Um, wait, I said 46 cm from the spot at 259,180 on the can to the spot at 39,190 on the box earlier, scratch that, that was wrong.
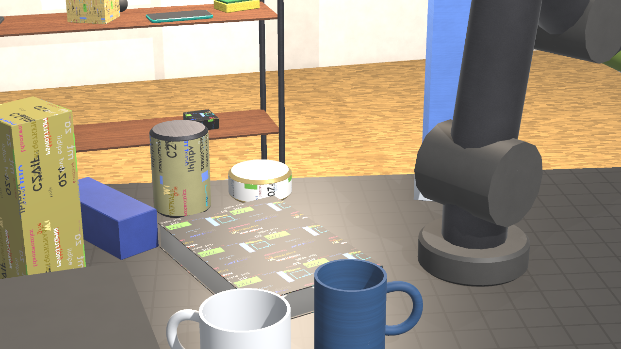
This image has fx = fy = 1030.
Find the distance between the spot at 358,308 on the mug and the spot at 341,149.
256.6 cm
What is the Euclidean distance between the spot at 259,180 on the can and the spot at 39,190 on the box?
35.5 cm
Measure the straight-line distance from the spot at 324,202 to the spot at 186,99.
275.4 cm
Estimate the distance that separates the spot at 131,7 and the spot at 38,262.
322.2 cm
